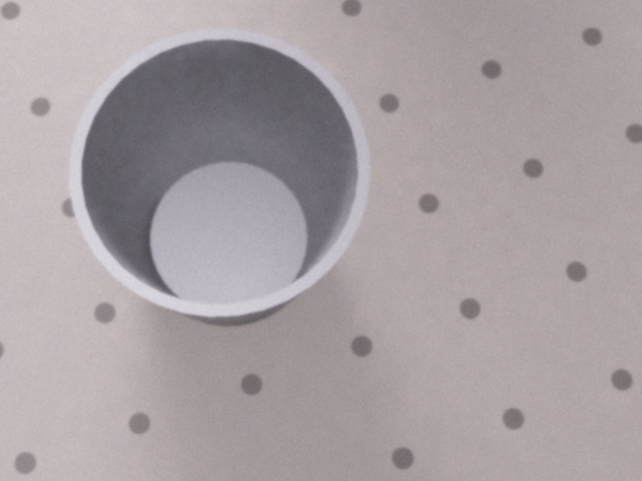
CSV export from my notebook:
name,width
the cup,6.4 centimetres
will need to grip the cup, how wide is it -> The width across the cup works out to 6.4 centimetres.
